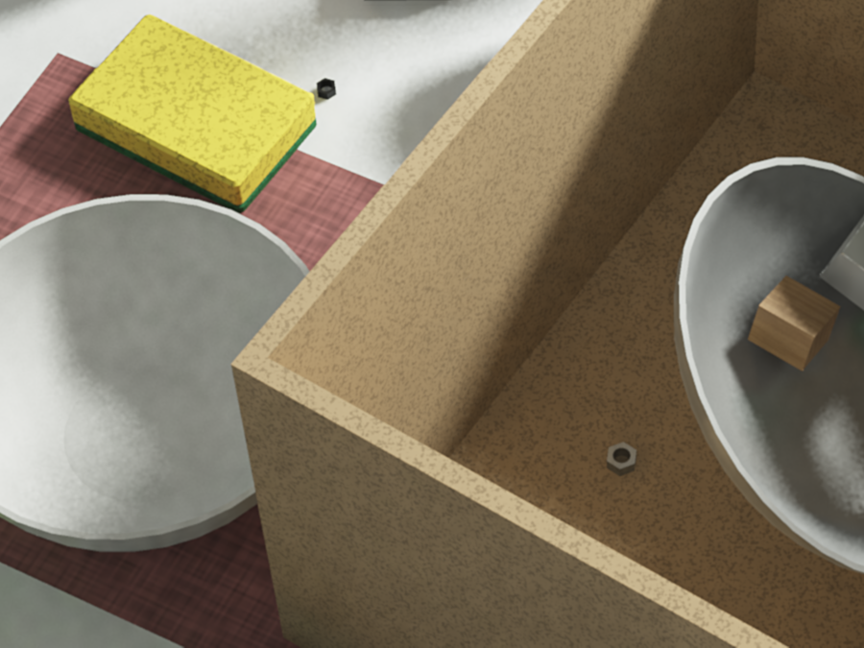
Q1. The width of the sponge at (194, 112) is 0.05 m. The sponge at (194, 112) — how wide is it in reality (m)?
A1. 0.05

